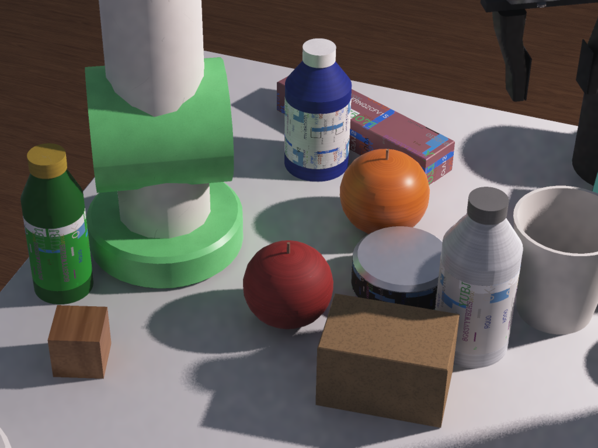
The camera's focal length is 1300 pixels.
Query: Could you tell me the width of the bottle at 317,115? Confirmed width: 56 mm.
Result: 56 mm
